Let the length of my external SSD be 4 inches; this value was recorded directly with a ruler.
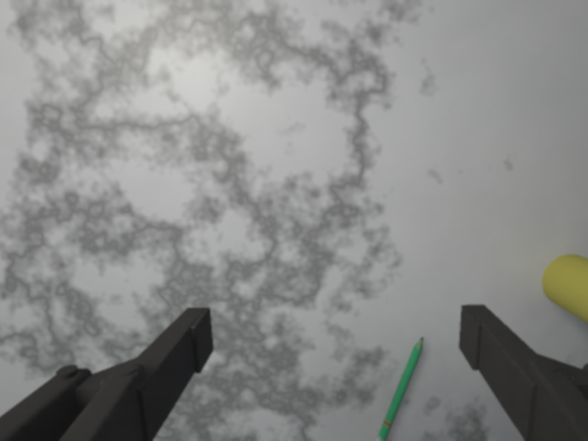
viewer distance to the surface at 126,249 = 11 inches.
